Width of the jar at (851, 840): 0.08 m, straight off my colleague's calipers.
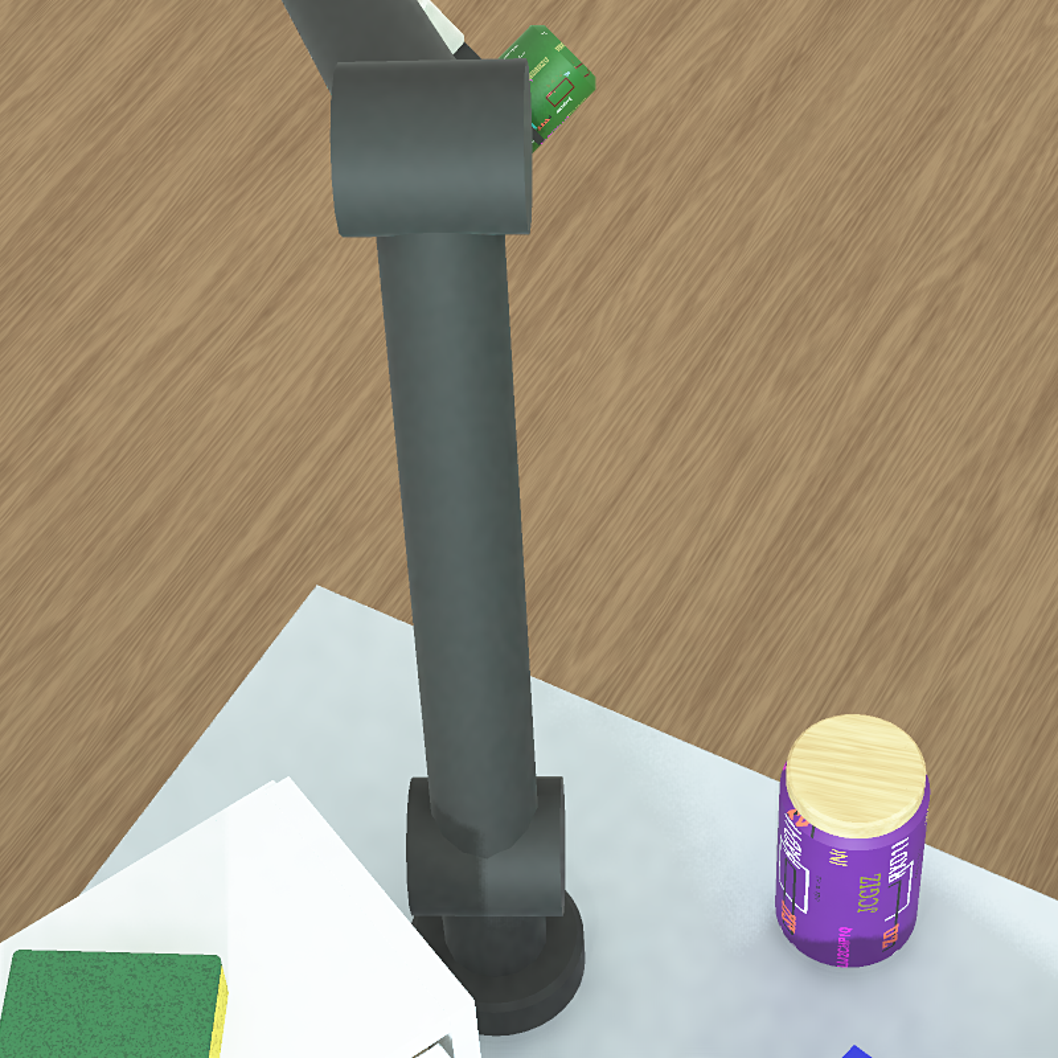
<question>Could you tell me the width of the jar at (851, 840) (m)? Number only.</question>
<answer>0.08</answer>
